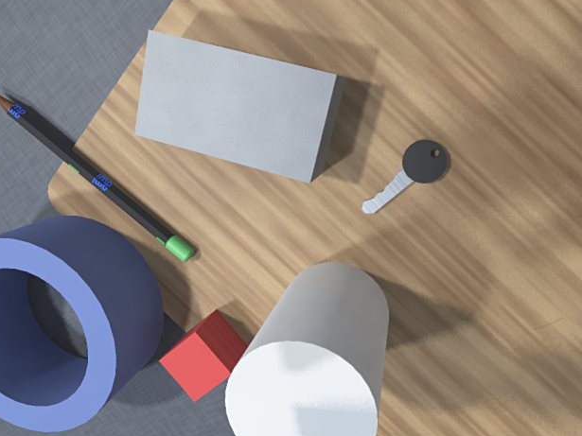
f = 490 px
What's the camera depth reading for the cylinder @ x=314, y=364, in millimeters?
169
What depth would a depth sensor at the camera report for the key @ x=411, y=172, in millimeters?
227
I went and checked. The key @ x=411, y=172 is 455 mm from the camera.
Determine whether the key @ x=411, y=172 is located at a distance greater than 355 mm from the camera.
yes
